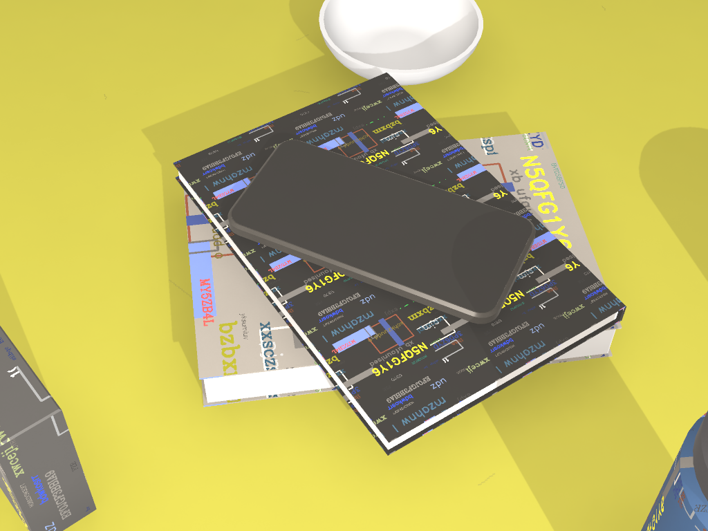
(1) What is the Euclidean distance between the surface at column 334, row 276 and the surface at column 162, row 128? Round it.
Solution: 0.18 m.
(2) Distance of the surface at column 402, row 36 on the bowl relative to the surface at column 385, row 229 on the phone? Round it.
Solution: 0.21 m.
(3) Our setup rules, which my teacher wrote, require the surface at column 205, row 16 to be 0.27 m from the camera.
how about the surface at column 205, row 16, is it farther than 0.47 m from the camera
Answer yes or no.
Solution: Yes.
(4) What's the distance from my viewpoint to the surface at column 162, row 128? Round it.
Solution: 0.67 m.
